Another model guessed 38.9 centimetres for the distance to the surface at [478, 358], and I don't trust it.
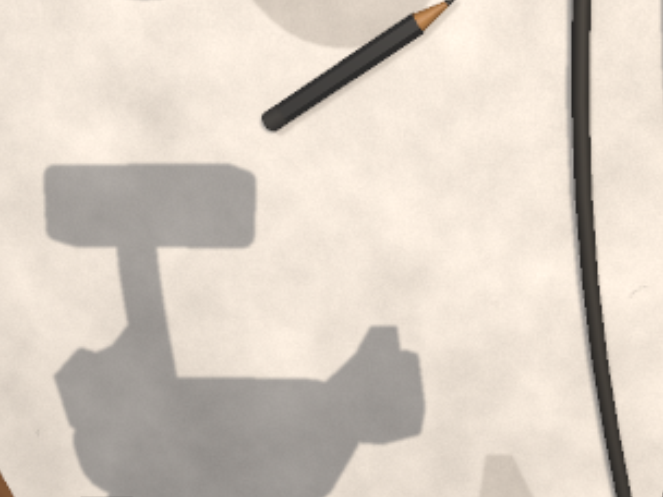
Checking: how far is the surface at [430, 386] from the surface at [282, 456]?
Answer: 7.8 centimetres.
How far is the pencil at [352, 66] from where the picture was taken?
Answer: 29.7 centimetres.
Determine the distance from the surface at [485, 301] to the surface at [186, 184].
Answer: 12.9 centimetres.
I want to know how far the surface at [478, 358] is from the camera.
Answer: 32.3 centimetres.
